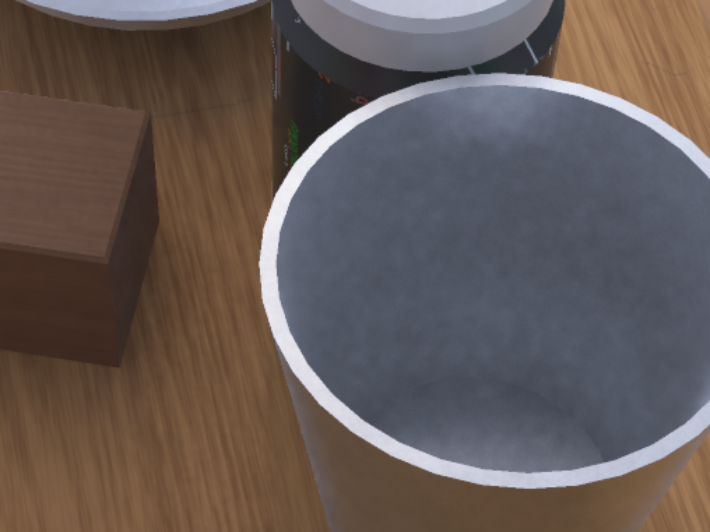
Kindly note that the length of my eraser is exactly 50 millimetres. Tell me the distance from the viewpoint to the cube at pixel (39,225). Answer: Roughly 426 millimetres
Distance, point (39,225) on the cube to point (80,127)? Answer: Roughly 28 millimetres
